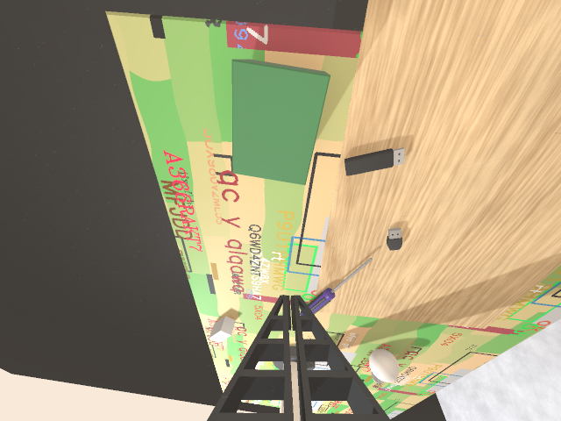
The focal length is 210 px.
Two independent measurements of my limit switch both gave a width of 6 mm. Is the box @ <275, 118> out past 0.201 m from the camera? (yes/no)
no
